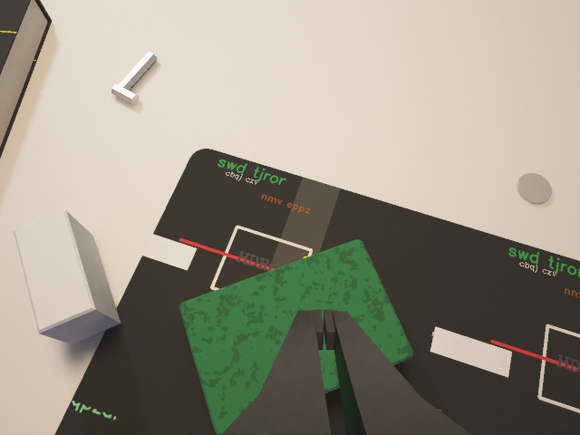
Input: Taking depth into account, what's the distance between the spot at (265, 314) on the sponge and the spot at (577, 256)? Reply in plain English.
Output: About 190 millimetres apart.
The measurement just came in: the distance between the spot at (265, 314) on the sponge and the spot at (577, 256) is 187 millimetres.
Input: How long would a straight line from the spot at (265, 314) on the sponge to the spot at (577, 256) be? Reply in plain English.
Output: I get 187 millimetres.
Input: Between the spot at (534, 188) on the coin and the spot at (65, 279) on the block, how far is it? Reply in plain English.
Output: Straight line: 267 millimetres.
